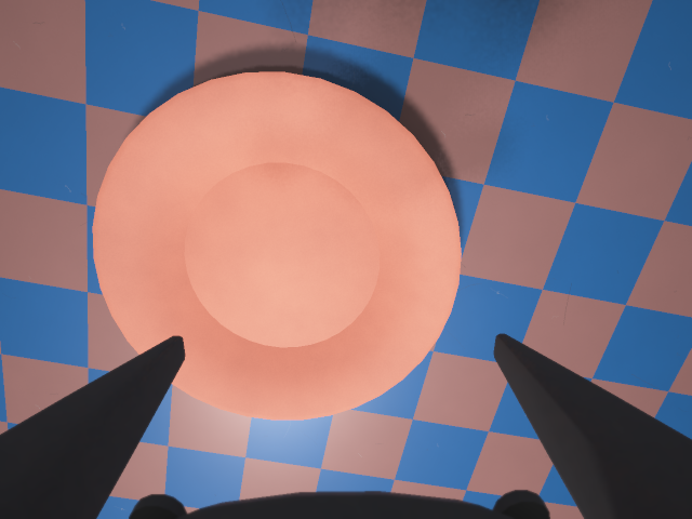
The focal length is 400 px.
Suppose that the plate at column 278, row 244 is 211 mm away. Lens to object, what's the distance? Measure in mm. Seen from the camera, the plate at column 278, row 244 lies at a depth of 211 mm.
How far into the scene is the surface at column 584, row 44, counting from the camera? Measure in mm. Measured from the camera, the surface at column 584, row 44 is 185 mm away.
